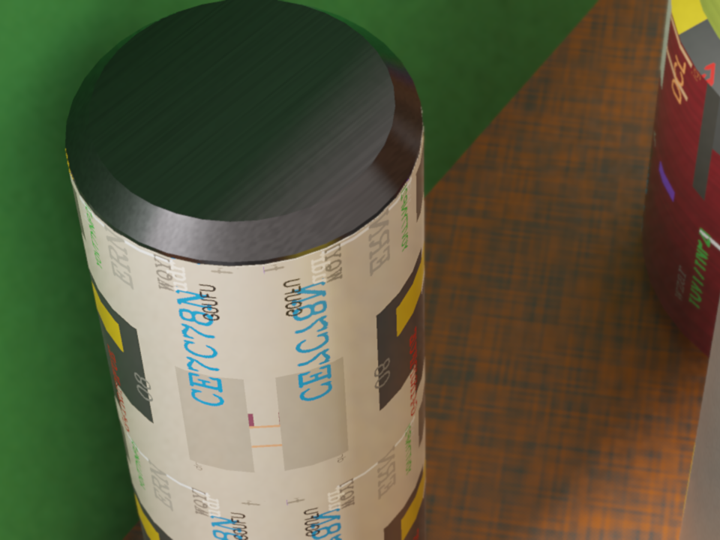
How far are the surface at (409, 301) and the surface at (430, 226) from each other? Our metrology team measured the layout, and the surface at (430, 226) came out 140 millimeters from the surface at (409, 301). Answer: 140 millimeters
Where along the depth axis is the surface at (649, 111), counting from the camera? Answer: 479 millimeters
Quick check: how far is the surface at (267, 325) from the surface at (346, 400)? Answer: 27 millimeters
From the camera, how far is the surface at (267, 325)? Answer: 300 millimeters
